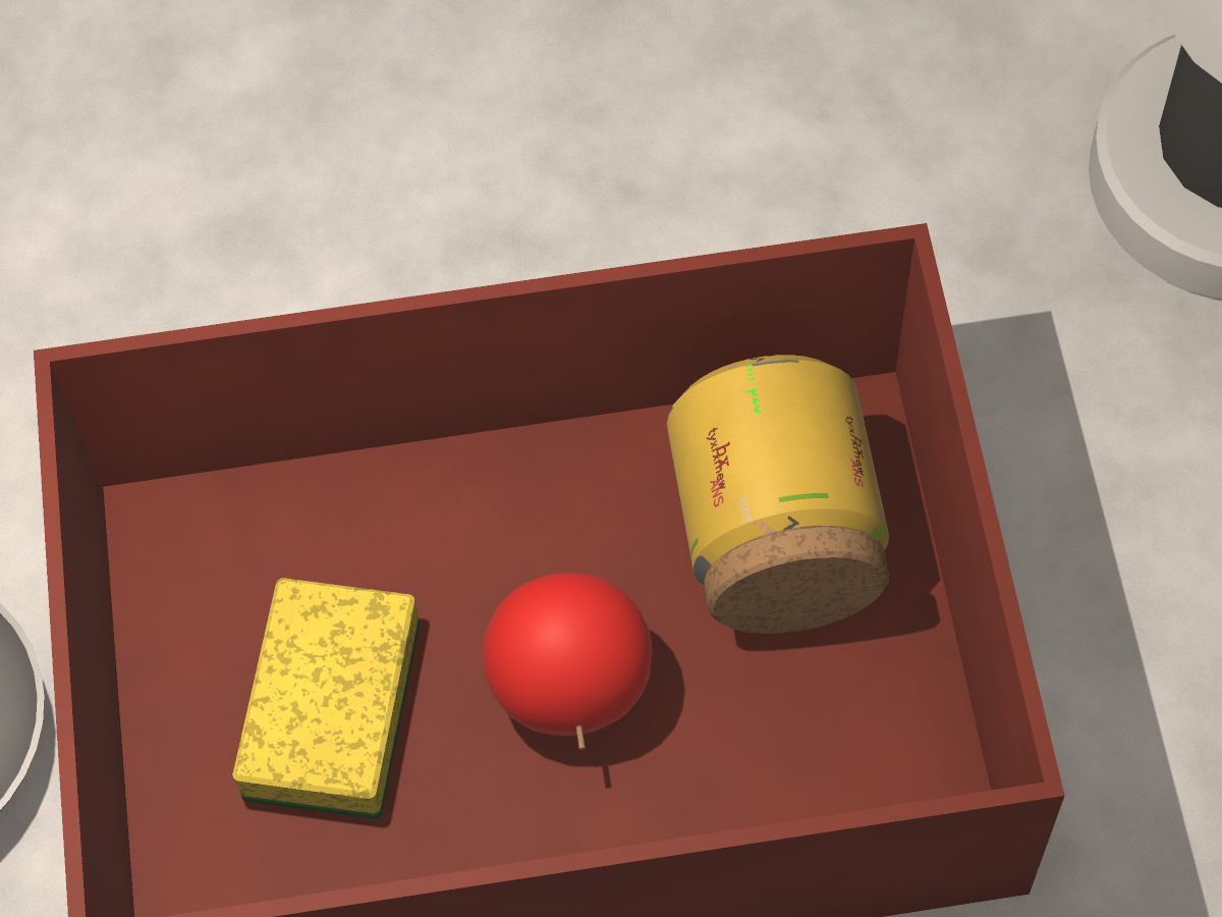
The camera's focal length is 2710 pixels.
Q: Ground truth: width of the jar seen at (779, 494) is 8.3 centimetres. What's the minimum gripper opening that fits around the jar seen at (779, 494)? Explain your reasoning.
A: Physical size ≈ 8.3 cm (your figure)
There's nothing to calculate: the width is 8.3 cm.
